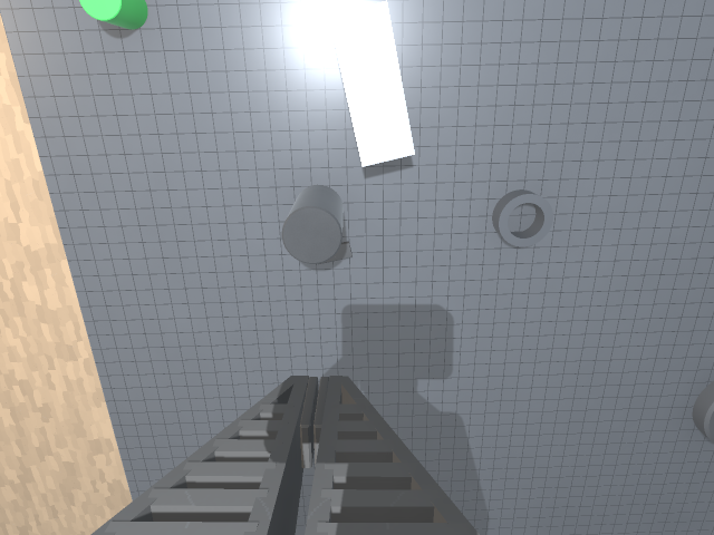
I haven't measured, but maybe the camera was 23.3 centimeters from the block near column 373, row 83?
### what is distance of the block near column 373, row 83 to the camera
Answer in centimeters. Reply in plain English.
The z-distance from the camera to the block near column 373, row 83 is 30.8cm.

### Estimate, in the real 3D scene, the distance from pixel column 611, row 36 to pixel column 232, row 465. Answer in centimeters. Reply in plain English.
The Euclidean distance from pixel column 611, row 36 to pixel column 232, row 465 measures 41.8cm.

